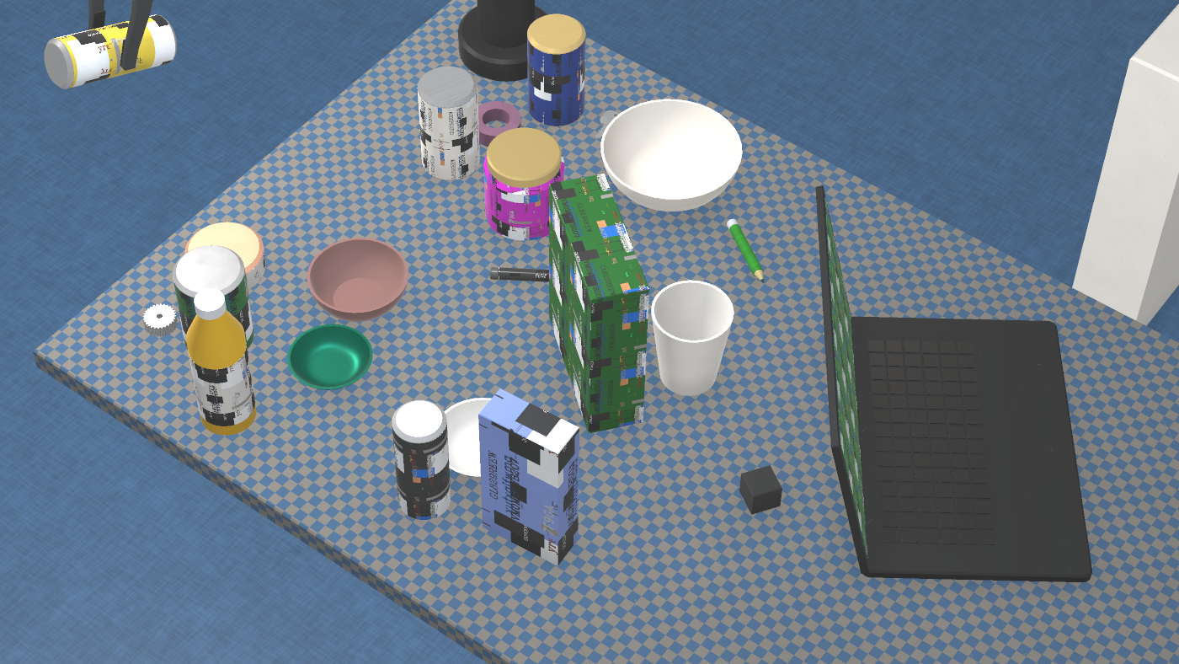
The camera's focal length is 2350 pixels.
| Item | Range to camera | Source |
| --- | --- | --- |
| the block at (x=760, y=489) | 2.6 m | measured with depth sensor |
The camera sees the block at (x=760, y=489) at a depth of 2.6 m.
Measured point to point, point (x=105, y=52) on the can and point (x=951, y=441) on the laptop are 1.07 m apart.
